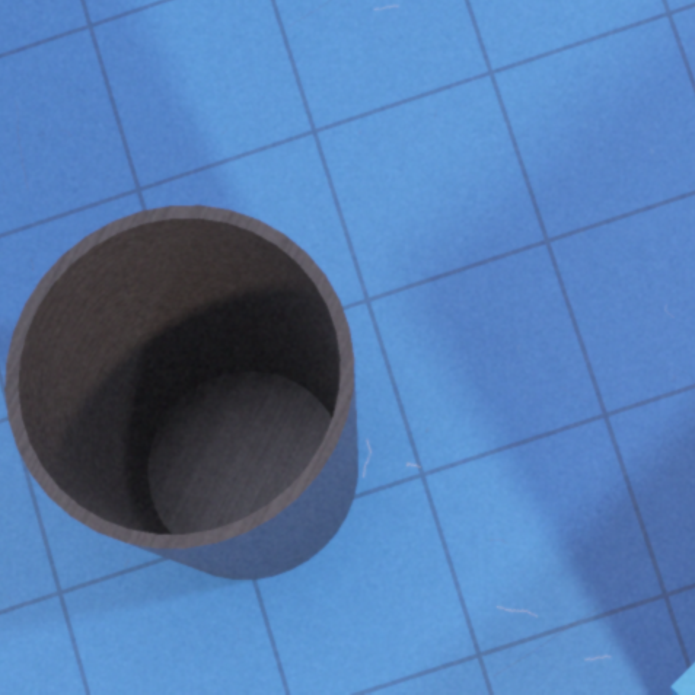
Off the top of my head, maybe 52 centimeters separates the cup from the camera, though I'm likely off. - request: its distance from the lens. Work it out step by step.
True size ≈ 7.6 cm
Edges: (5, 392), (354, 392)
Size in the image = 354 − 5 = 349 px
Focal length ≈ 3420 px
Distance from the camera = focal length × true size ÷ size in the image = 3420 × 7.6 ÷ 349 = 74.5 cm
